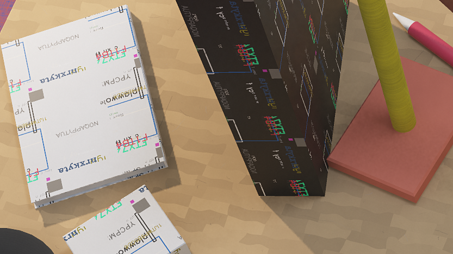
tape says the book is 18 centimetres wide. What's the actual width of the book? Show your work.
True size = 18.0 cm (your figure)
So the width is 18.0 cm.
